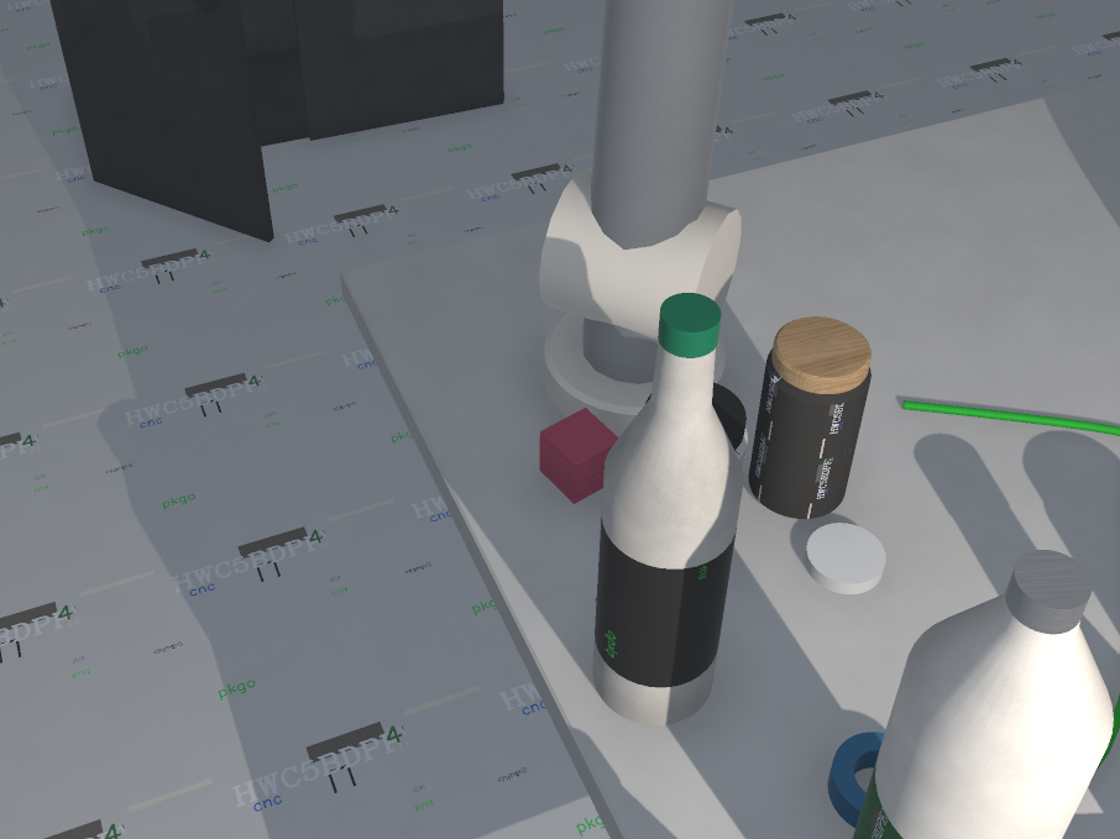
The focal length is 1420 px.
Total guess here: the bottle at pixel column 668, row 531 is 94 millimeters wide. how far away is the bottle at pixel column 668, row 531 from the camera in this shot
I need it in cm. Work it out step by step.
Actual size: about 7.3 cm
Endpoints: (603, 504), (738, 513)
Size in pixels = sqrt((738 - 603)^2 + (513 - 504)^2) = 135 px
Distance = focal length * actual size / size in pixels = 1420 * 7.3 / 135 = 76.8 cm
